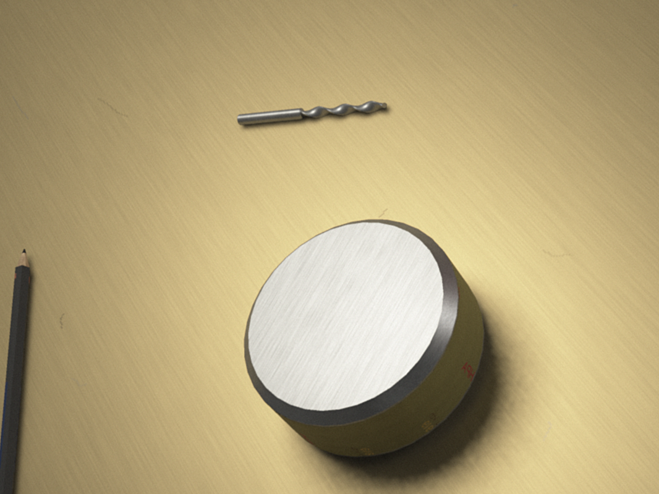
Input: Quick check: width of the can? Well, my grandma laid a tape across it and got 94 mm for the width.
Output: 94 mm
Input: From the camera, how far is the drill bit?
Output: 743 mm
